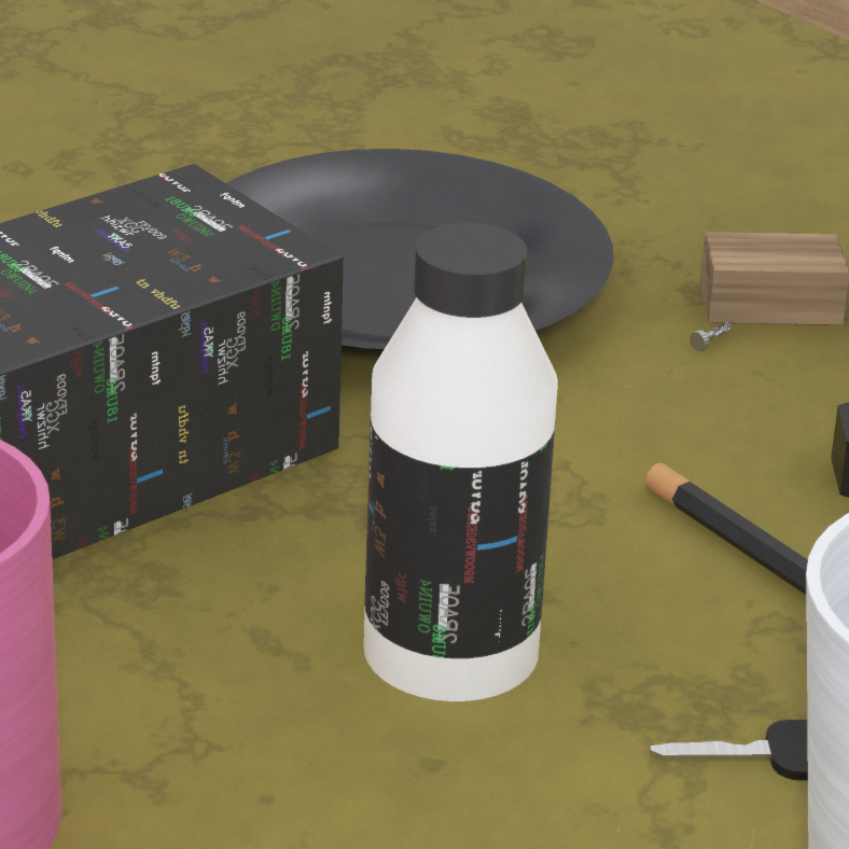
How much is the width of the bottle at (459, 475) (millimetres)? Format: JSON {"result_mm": 50}
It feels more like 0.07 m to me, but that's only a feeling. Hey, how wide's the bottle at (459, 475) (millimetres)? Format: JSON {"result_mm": 50}
